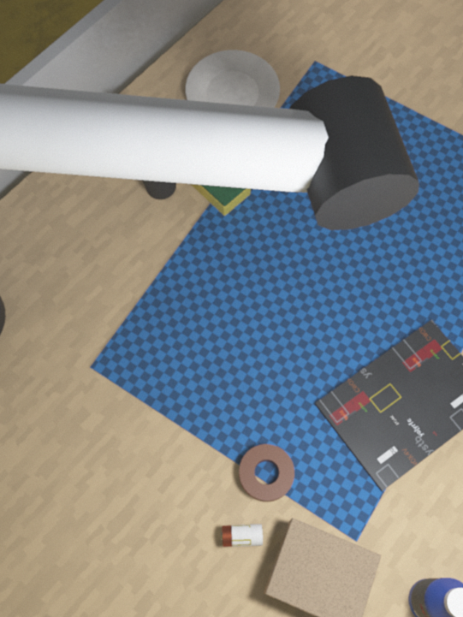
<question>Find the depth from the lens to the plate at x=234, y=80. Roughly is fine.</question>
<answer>around 119 centimeters</answer>
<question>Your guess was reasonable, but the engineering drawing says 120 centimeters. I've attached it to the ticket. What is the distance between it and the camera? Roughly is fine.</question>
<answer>120 centimeters</answer>
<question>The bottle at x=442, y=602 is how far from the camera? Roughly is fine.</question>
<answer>around 83 centimeters</answer>
